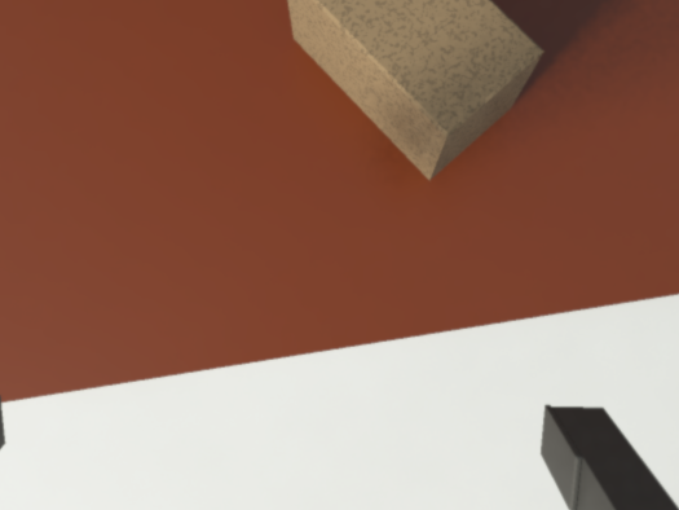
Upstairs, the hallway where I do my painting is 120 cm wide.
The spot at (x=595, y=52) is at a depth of 24.5 cm.
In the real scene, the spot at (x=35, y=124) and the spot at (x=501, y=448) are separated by 17.7 cm, point to point.
